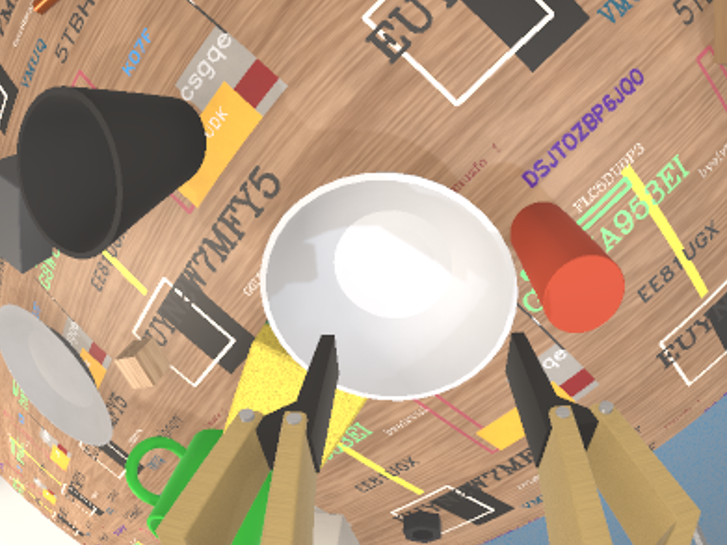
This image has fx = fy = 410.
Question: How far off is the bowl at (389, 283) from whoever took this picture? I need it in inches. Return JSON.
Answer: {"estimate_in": 8.6}

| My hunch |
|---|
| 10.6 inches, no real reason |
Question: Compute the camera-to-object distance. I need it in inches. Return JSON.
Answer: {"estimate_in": 8.6}

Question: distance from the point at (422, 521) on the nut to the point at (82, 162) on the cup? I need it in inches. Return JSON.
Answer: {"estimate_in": 14.2}

